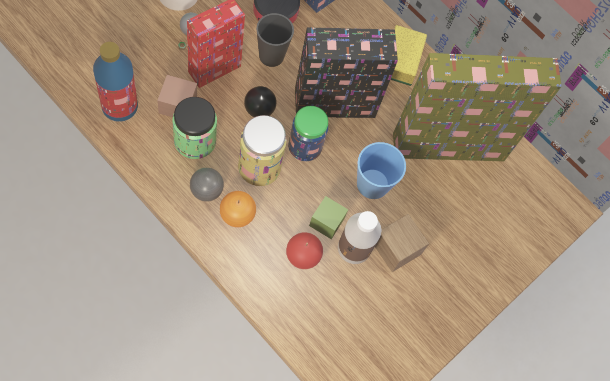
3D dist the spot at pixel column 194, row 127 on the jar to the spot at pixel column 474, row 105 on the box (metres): 0.45
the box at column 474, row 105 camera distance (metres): 1.39
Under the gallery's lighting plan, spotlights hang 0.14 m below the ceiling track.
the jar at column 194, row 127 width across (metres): 0.07
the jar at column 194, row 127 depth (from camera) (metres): 1.44
